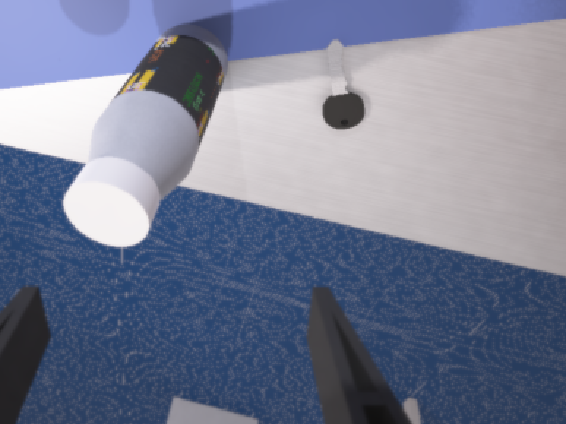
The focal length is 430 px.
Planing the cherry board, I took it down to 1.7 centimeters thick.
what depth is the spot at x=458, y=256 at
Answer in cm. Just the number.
148.4
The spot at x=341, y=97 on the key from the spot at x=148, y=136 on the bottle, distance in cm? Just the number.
12.3
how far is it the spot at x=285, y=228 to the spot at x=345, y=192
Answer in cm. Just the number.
117.6
